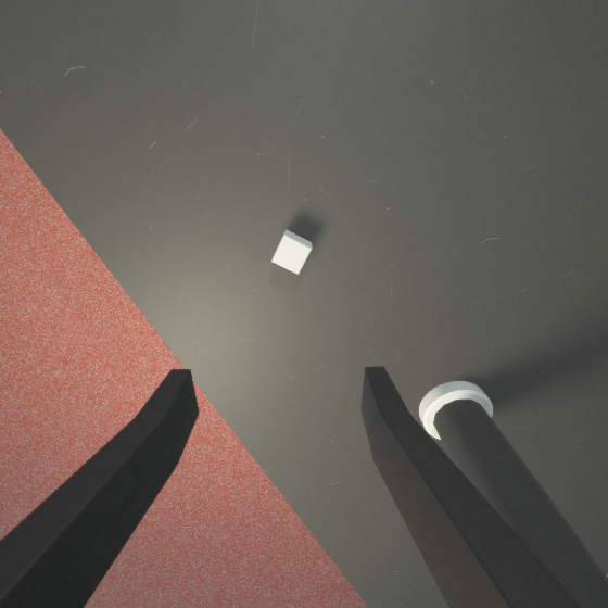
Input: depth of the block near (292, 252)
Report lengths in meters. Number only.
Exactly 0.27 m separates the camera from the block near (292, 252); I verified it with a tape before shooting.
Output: 0.27
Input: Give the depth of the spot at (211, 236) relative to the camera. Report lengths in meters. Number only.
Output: 0.289
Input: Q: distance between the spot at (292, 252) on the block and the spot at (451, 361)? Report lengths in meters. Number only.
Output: 0.23
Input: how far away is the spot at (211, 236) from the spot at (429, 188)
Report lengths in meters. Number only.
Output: 0.209
